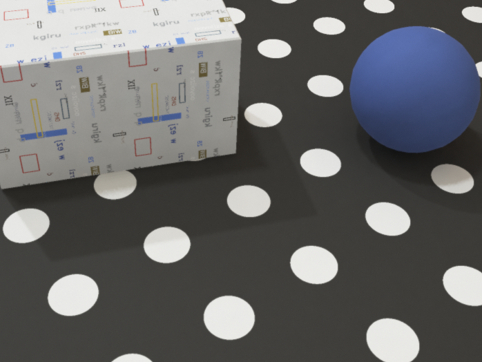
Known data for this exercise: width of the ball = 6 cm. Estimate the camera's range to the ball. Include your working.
True size = 6.0 cm (your figure)
Edge pixels: (349, 89), (479, 89)
Apparent size = 479 - 349 = 130 px
Focal length: about 710 px
Distance from the camera = focal length * true size / apparent size = 710 * 6.0 / 130 = 32.8 cm
